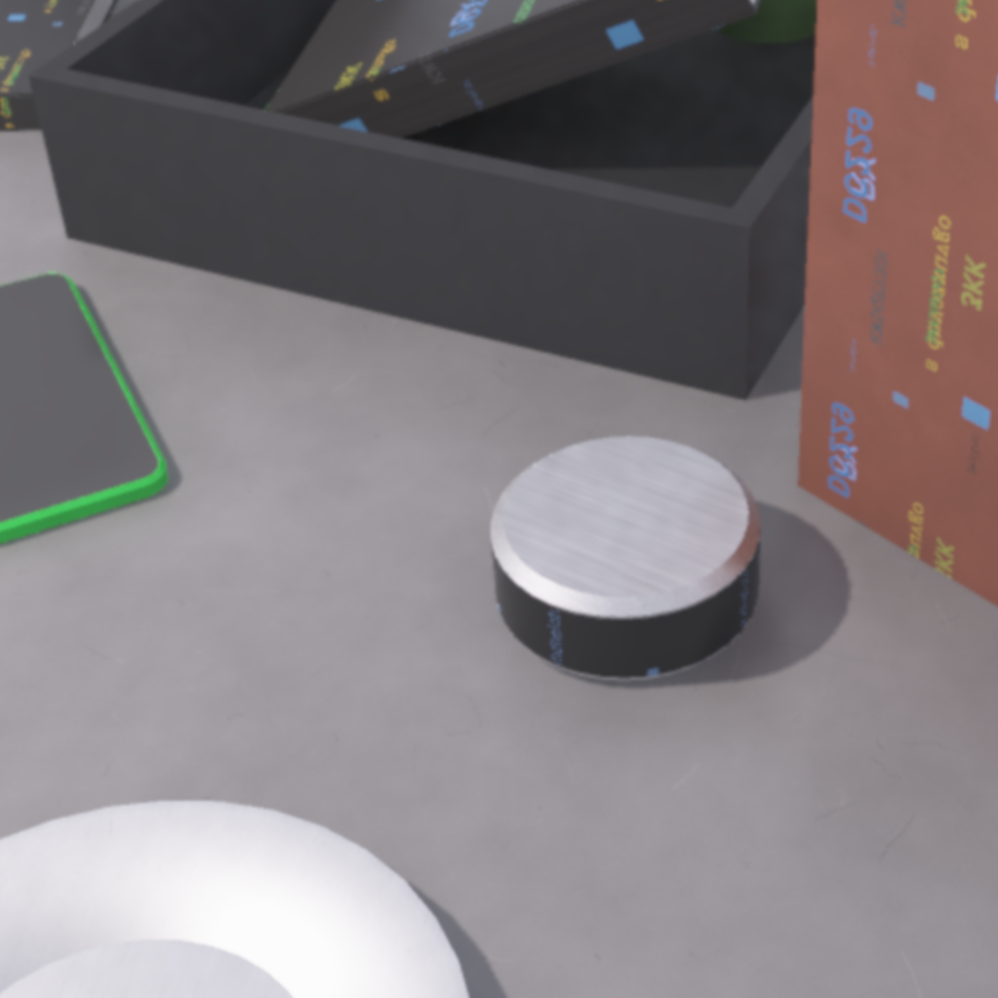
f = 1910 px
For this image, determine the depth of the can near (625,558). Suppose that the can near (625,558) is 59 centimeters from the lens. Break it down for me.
Distance from the camera = 59.0 cm (as stated)
No estimate is needed, so the answer is 59.0 cm.
